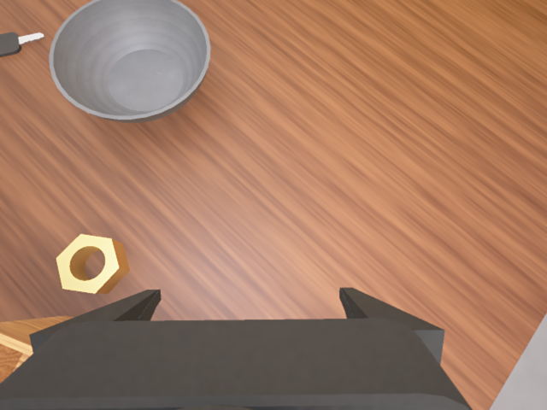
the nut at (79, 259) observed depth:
22.9 centimetres
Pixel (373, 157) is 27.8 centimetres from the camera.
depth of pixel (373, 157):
27.8 centimetres
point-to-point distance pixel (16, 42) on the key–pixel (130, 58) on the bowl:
10.6 centimetres
